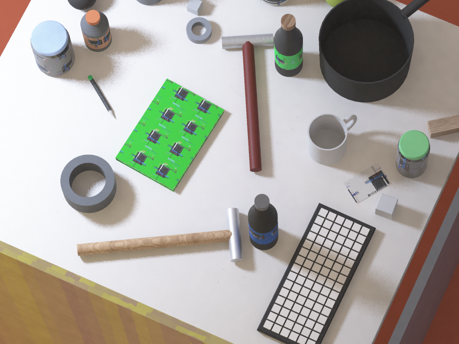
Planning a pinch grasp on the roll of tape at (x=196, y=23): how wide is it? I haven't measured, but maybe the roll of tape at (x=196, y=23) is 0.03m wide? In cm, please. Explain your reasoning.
Distance from the camera ≈ 434.7 cm
Edge pixels: (186, 31), (211, 28)
Size in pixels = √((211 − 186)² + (31 − 28)²) = 25 px
Focal length ≈ 2030 px
Real size = distance from the camera × size in pixels ÷ focal length = 434.7 × 25 ÷ 2030 = 5.4 cm
